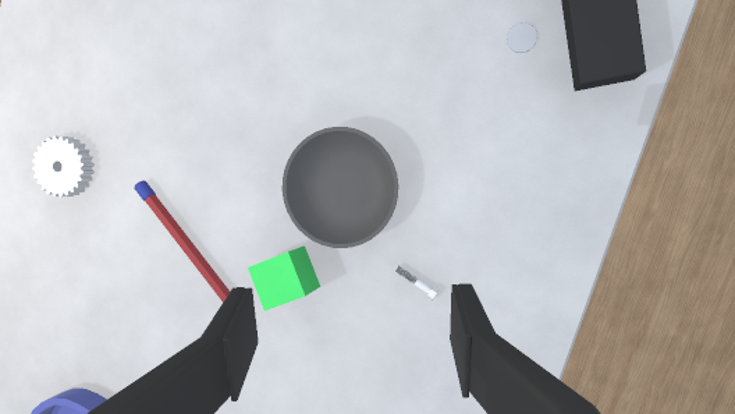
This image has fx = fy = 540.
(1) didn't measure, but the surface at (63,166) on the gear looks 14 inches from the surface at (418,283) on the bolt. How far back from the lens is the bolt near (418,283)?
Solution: 15.6 inches
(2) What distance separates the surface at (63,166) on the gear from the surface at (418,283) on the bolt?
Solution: 12.2 inches
